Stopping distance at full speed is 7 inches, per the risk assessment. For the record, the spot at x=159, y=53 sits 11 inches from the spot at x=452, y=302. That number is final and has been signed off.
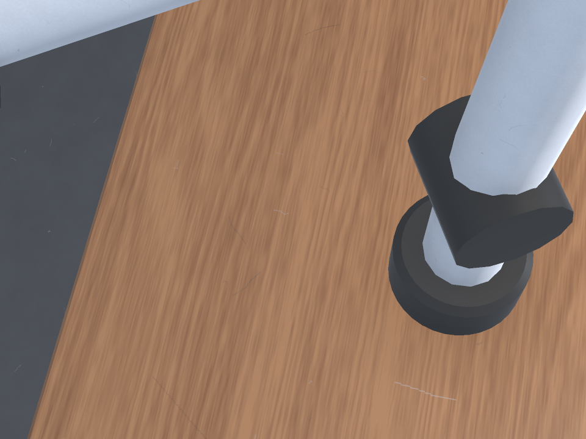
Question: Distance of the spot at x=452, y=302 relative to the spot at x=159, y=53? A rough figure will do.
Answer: From what you told me, 11 inches.

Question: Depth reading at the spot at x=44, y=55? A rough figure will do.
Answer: It's 79 inches away.

